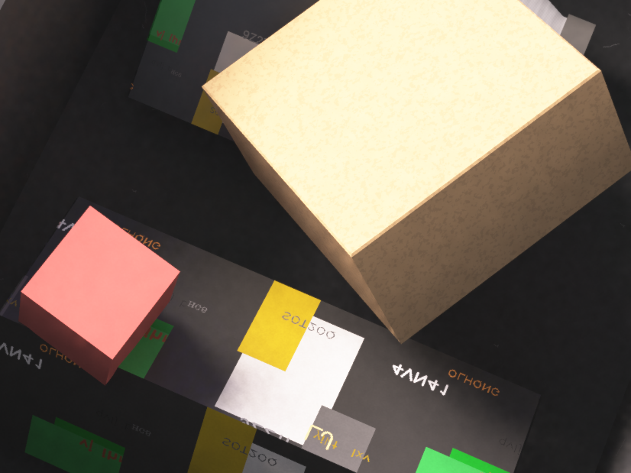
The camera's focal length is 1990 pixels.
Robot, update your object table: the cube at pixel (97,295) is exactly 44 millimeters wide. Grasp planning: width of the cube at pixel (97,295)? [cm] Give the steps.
Physical size ≈ 4.4 cm (given)
There's nothing to calculate: the width is 4.4 cm.
